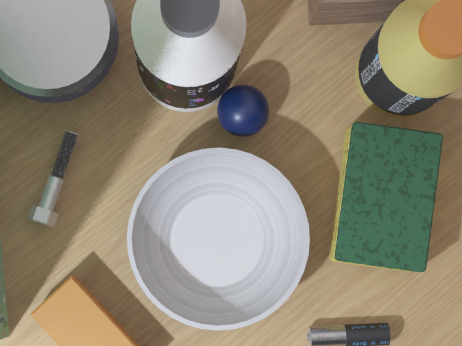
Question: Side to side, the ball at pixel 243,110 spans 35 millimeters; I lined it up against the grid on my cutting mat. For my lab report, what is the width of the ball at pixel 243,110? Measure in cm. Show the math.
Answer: True size: about 3.5 cm (from the question)
Answer: 3.5 cm
